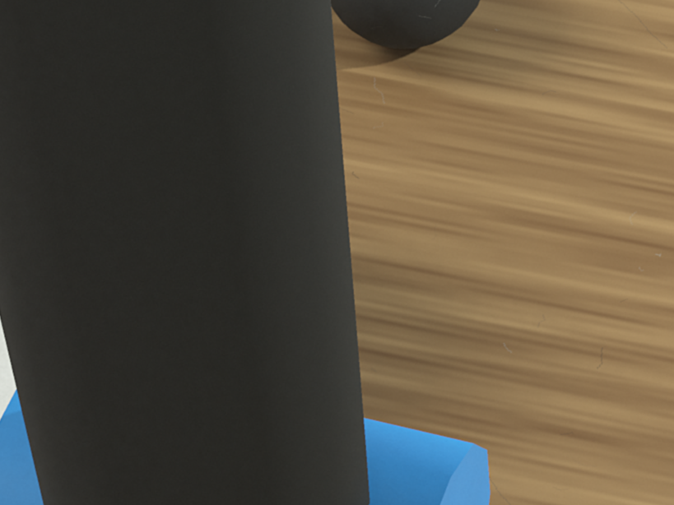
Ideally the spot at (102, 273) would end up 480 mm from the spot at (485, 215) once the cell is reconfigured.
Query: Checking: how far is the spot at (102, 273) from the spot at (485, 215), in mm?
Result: 368
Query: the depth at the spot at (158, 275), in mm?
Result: 405
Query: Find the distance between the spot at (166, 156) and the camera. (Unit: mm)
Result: 387
